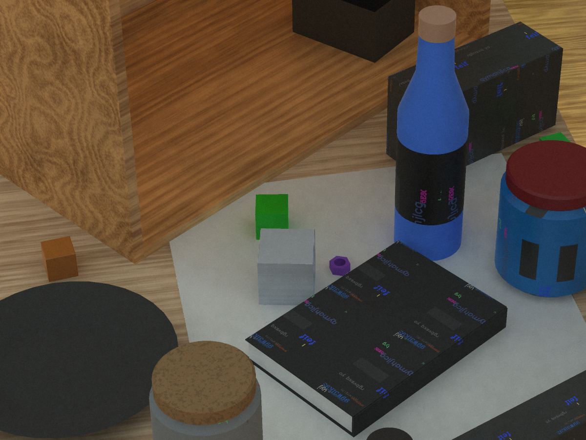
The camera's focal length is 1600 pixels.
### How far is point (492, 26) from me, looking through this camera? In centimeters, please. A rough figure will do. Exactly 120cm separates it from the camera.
120cm

